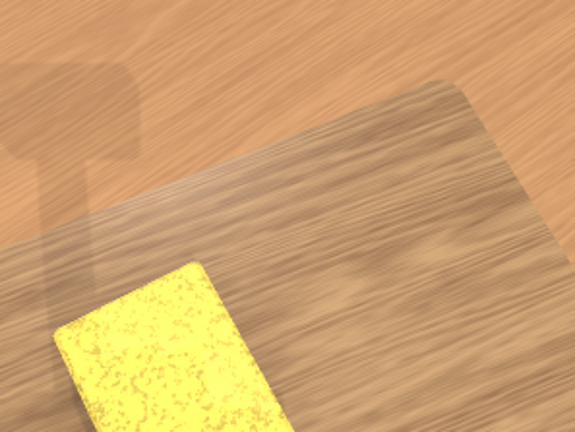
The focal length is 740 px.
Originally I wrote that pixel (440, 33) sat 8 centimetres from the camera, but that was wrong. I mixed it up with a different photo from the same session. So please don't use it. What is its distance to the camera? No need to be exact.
36 centimetres
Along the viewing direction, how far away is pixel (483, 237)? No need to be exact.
32 centimetres
